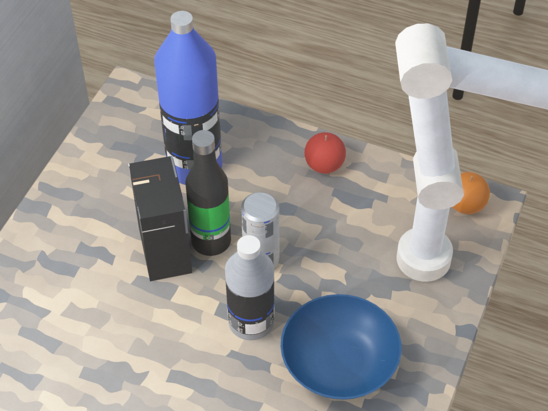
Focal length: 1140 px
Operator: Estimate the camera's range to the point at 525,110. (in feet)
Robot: Roughly 9.8 feet
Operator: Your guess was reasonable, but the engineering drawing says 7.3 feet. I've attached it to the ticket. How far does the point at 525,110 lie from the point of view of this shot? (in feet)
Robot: 7.3 feet
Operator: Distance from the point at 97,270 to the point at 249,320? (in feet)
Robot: Roughly 0.6 feet
